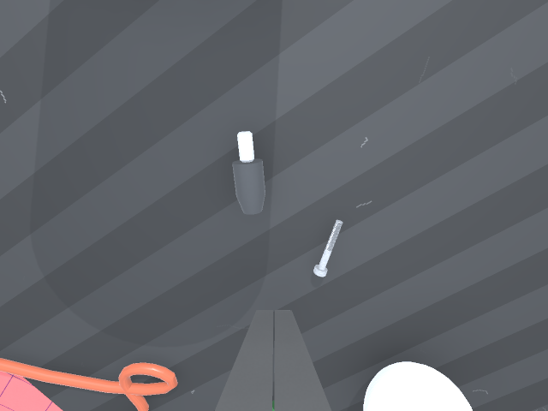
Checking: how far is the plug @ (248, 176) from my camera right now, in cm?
11 cm.
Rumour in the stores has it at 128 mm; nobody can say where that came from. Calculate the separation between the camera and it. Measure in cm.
11 cm.
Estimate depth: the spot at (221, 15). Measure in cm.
10.4 cm.
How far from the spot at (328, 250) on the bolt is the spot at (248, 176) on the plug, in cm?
4.7 cm.
